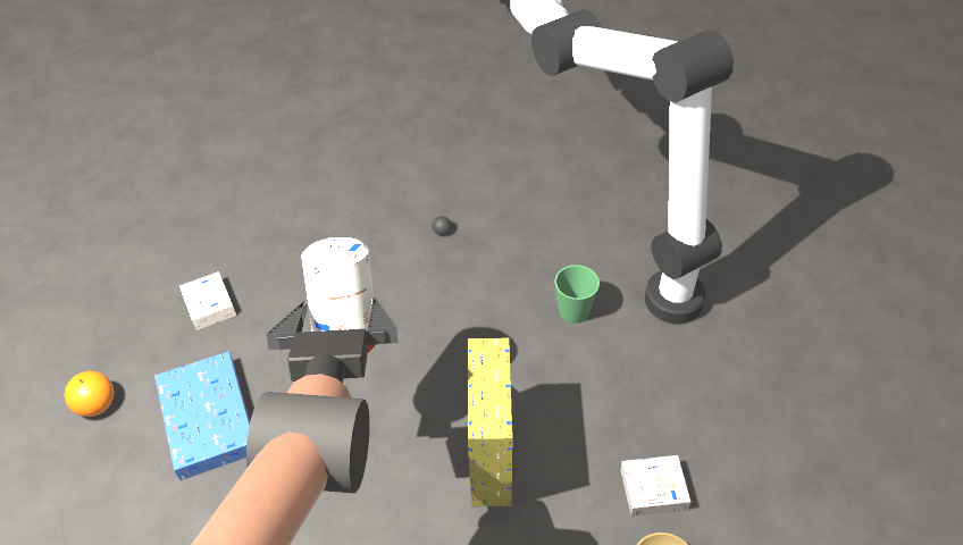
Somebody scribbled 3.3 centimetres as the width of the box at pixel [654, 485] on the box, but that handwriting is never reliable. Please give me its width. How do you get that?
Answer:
Depth ≈ 131.1 cm
Edge pixels: (624, 488), (685, 481)
Apparent size = √((685 - 624)² + (488 - 481)²) = 61 px
Focal length ≈ 900 px
Actual size = depth × apparent size / focal length = 131.1 × 61 / 900 = 8.9 cm
